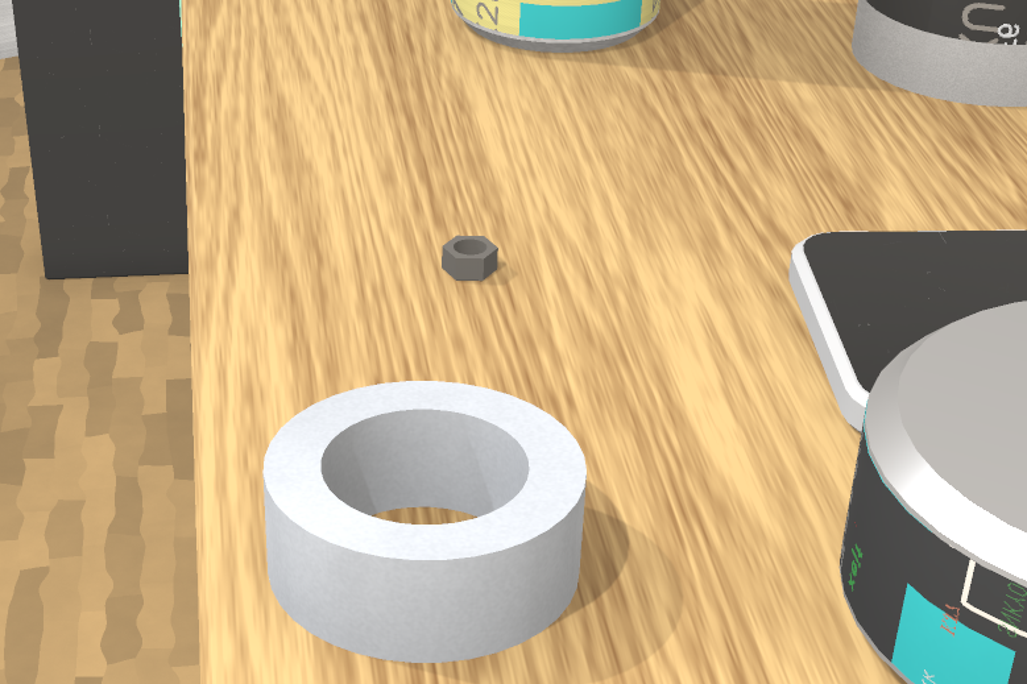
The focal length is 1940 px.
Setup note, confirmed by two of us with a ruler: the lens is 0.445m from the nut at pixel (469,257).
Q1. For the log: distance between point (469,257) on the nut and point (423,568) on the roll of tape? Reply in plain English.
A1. Straight line: 0.141m.

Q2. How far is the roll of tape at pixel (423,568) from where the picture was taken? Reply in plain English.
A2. It's 0.325m away.

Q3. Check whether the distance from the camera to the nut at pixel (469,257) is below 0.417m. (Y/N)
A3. N

